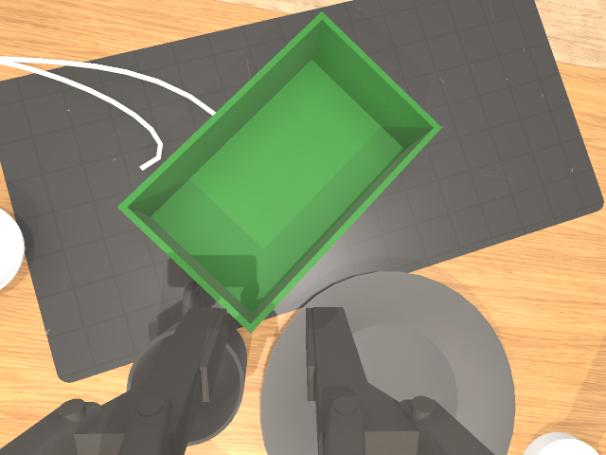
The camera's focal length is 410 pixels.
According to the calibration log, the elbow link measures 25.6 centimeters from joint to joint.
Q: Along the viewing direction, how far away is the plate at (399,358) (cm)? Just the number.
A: 43
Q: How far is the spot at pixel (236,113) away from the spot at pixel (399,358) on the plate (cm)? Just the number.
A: 29.8
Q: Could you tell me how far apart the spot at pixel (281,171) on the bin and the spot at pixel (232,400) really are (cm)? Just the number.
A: 22.9
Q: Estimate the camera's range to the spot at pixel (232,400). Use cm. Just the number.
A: 36.9
